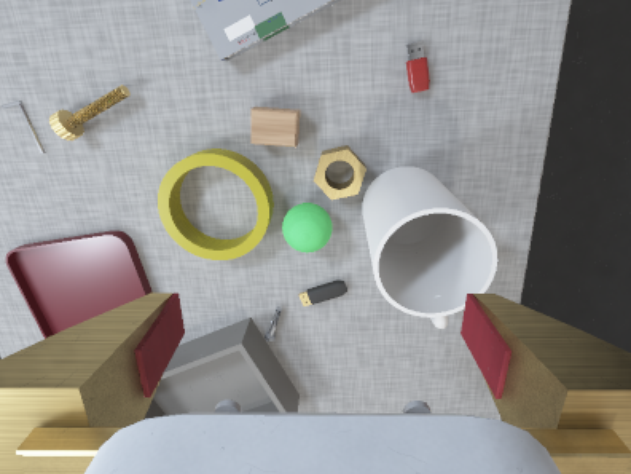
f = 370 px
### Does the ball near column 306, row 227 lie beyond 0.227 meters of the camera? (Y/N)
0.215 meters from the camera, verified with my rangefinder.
N

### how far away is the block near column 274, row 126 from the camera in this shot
Roughly 0.206 meters

